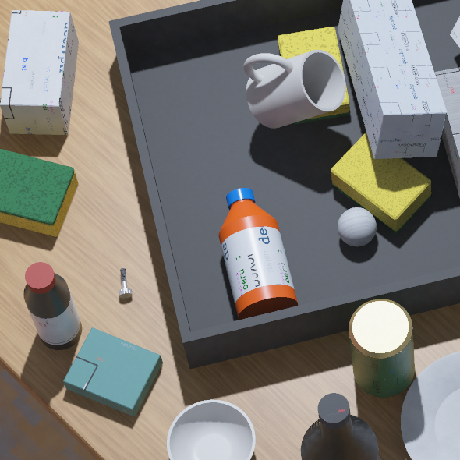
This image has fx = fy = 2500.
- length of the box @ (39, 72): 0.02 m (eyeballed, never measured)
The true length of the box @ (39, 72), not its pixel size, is 0.14 m.
